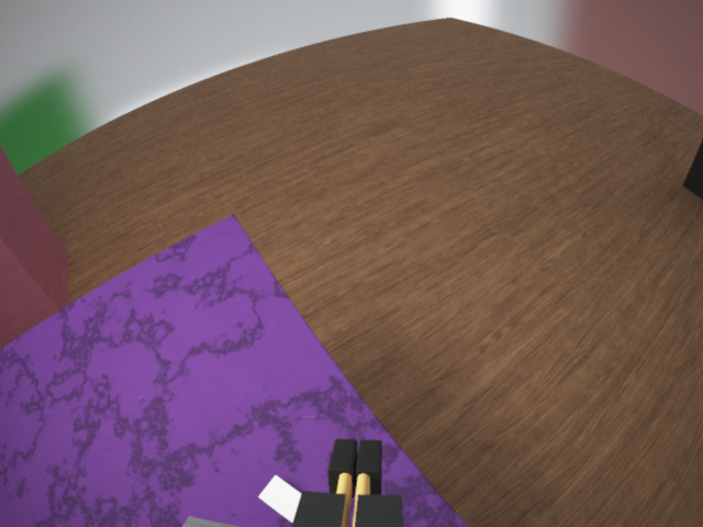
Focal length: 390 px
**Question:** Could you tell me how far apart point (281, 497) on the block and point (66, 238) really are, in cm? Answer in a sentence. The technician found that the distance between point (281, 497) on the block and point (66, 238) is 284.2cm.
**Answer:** I get 284.2 centimetres.

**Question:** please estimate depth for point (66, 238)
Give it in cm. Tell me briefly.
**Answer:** 235.1 centimetres.

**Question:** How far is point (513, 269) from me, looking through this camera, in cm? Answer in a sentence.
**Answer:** The depth is 173.4 centimetres.

